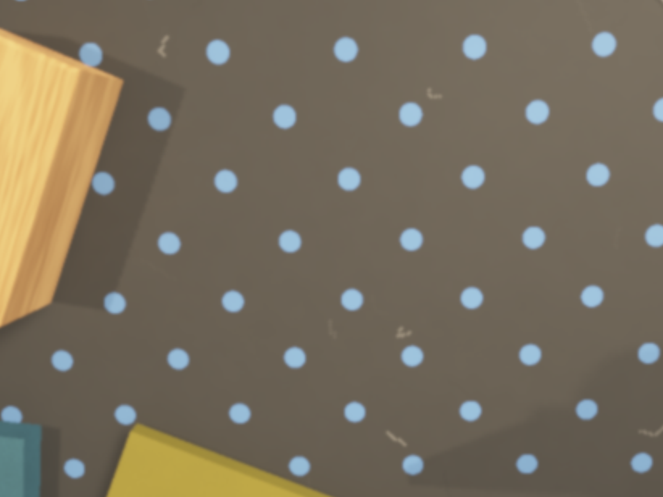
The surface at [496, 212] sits 6.8 in from the camera.
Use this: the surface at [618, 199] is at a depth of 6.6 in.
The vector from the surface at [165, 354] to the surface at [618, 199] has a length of 5 in.
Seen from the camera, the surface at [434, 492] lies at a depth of 7.2 in.
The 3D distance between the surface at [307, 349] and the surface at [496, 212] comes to 2.5 in.
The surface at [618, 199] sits 6.6 in from the camera.
